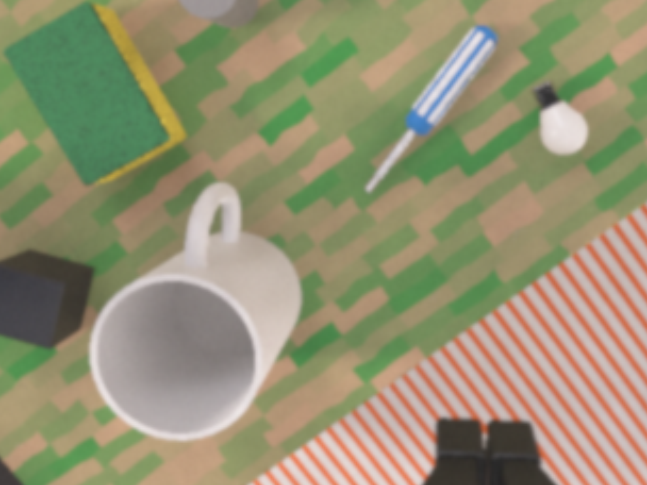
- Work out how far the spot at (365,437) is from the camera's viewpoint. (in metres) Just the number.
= 1.155
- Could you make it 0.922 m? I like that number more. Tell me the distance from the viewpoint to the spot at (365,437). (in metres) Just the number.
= 1.155
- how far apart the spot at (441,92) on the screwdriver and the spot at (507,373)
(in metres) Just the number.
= 0.789
